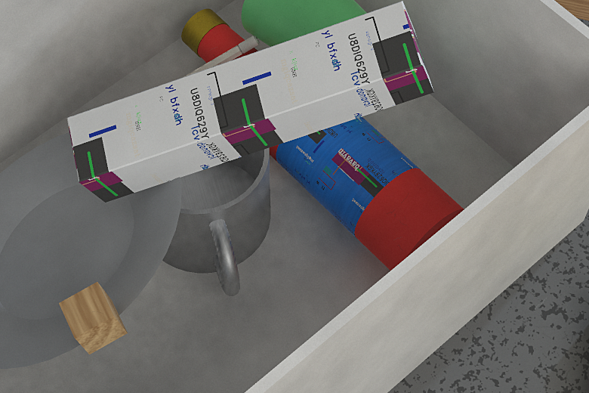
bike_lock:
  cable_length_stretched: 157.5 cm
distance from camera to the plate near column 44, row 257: 76.8 cm
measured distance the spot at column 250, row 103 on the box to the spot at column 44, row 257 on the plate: 16.7 cm
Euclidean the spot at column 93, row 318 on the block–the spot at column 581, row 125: 28 cm
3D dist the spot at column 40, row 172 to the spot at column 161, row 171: 11.5 cm
